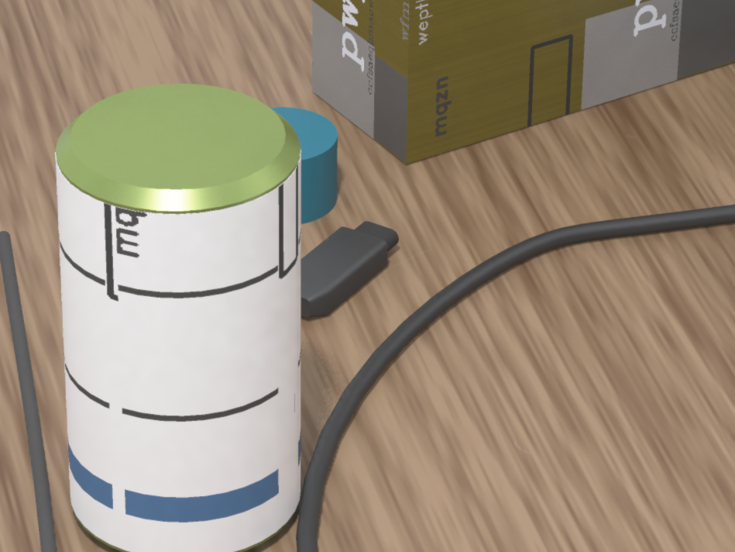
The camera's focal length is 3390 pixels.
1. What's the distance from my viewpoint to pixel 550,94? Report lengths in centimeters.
116 cm.
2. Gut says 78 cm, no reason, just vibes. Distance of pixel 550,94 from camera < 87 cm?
No.
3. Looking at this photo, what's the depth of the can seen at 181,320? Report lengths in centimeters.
90 cm.
